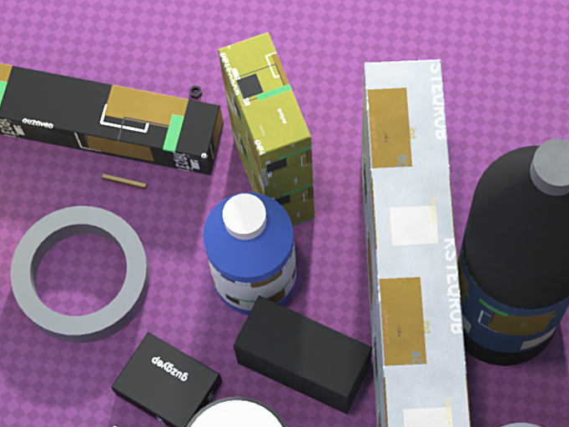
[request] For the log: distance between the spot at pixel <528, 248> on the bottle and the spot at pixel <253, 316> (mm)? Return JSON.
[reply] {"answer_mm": 265}
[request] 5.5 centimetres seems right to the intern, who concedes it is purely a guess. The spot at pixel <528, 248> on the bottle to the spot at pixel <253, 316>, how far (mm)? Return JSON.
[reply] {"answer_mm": 265}
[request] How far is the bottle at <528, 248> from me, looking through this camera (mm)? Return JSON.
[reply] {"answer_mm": 888}
